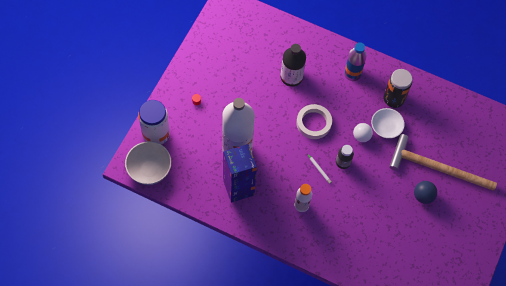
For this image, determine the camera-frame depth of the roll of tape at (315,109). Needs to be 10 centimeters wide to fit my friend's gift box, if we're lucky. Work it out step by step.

True size ≈ 10.4 cm
Opposite edges: (296, 121), (331, 121)
Apparent size = 331 - 296 = 35 px
Focal length ≈ 860 px
Distance = focal length * true size / apparent size = 860 * 10.4 / 35 = 255.5 cm
